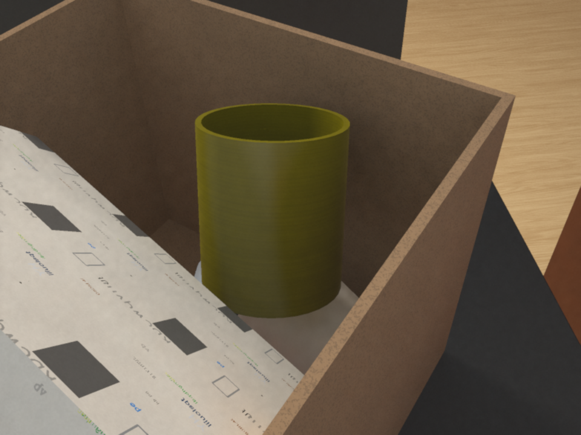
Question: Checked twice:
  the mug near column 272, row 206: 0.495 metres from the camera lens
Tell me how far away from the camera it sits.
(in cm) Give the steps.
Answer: Depth ≈ 49.5 cm (from the question)
So the depth is 49.5 cm.
